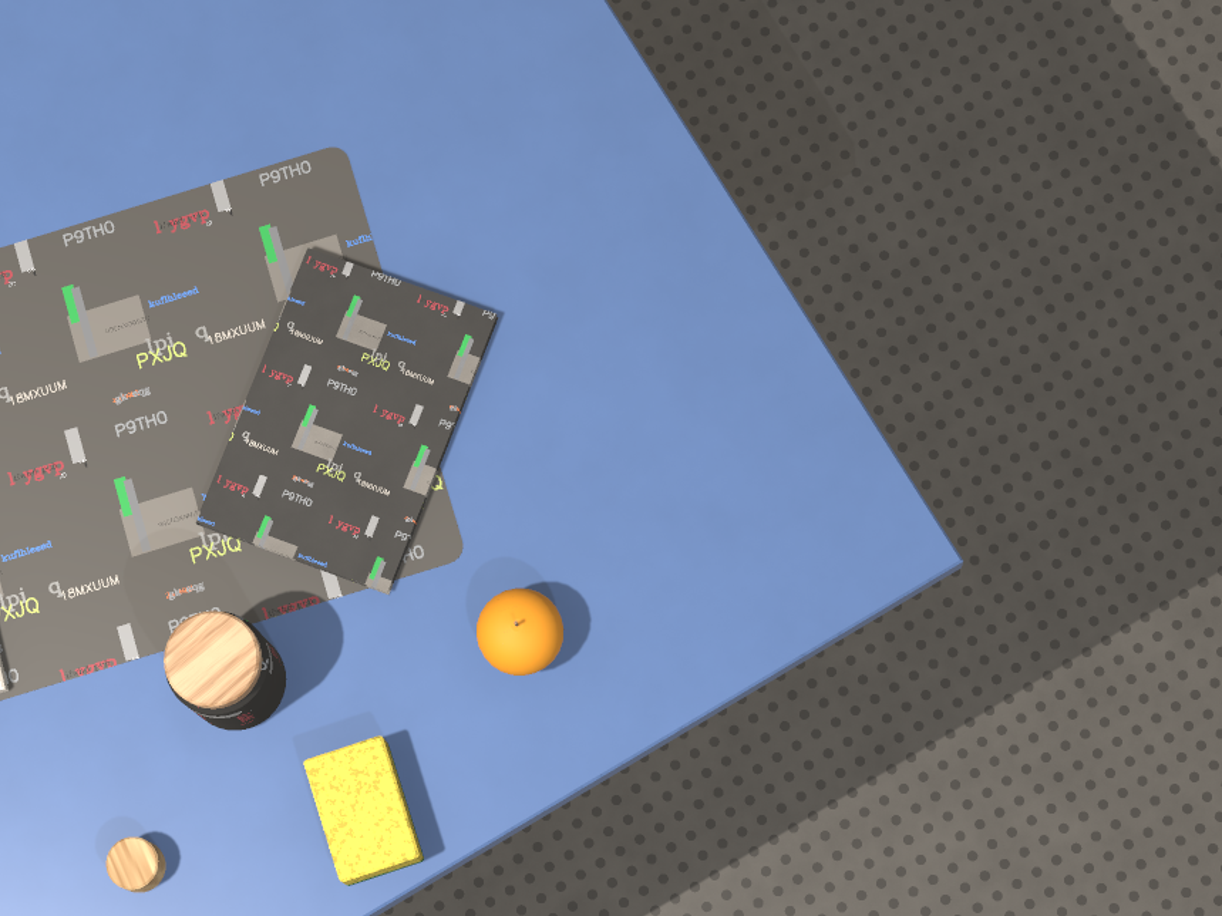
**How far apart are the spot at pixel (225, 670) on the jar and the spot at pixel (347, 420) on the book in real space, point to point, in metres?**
about 0.24 metres

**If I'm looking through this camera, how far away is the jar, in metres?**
about 2.1 metres

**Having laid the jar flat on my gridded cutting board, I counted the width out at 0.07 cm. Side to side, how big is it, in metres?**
That 0.07 cm doesn't fit this picture. I'd estimate 0.07 metres.

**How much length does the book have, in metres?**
about 0.23 metres

